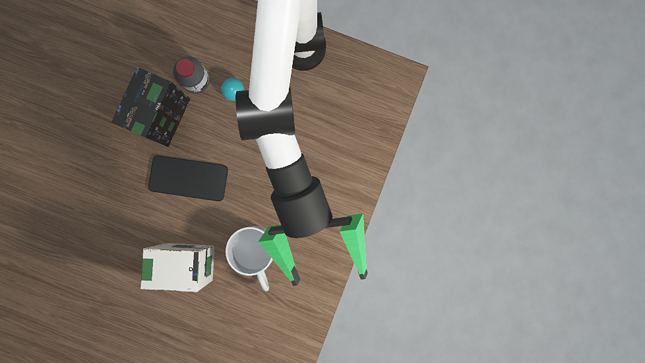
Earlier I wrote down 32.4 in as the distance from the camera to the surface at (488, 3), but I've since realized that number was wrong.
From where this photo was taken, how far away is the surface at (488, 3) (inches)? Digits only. 81.4
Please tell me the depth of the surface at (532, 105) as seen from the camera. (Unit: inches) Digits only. 81
